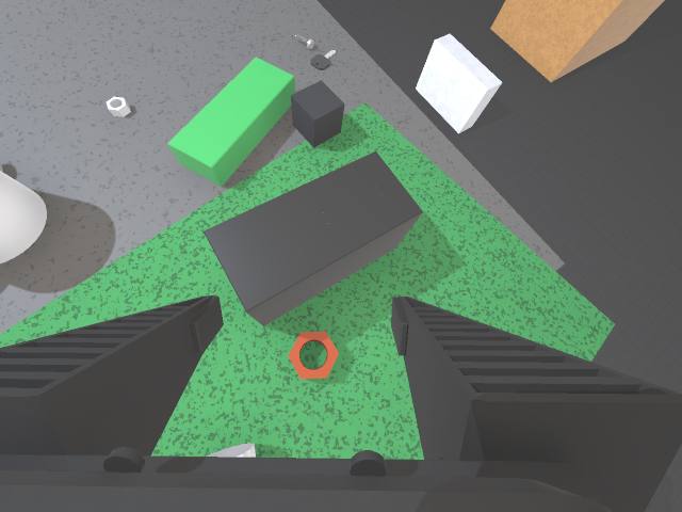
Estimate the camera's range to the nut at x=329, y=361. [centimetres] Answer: 25cm.
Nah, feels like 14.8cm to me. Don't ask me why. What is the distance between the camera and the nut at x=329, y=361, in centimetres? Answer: 25cm.
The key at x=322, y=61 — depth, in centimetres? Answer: 40.3cm.
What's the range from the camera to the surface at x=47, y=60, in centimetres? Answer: 35.6cm.
